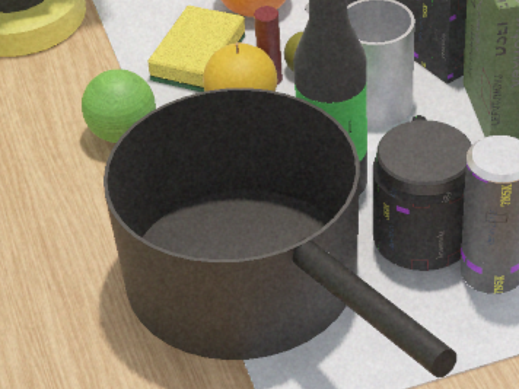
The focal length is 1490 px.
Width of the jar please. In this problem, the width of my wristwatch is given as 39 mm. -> In reality, the jar is 73 mm wide.
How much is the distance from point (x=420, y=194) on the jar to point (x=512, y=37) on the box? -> The segment joining point (x=420, y=194) on the jar and point (x=512, y=37) on the box has a length of 179 mm.
